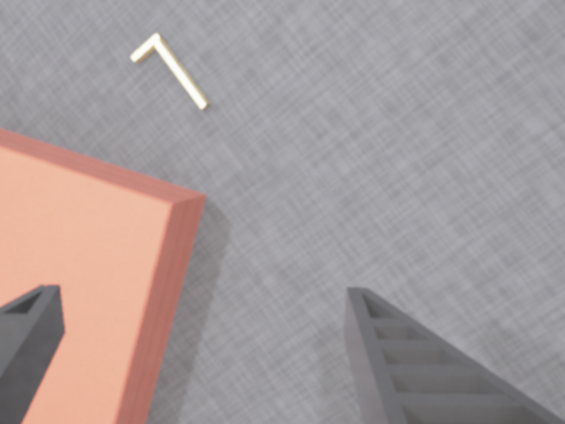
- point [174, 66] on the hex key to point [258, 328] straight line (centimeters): 10.6
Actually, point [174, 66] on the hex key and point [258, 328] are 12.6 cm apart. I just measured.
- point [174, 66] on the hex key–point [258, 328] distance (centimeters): 12.6
